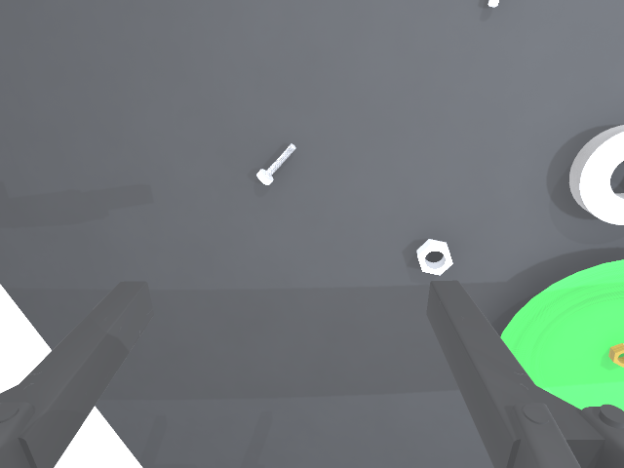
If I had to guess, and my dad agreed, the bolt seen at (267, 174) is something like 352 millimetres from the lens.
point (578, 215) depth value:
307 millimetres
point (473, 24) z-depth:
278 millimetres
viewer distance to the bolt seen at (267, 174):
337 millimetres
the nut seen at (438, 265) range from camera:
336 millimetres
